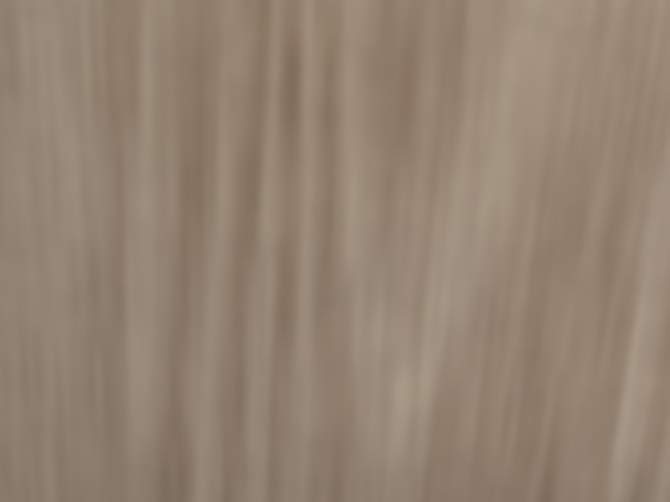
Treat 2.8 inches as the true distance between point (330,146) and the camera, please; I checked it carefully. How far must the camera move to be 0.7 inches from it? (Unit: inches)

2.1 inches

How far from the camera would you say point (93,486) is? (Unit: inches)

3.2 inches

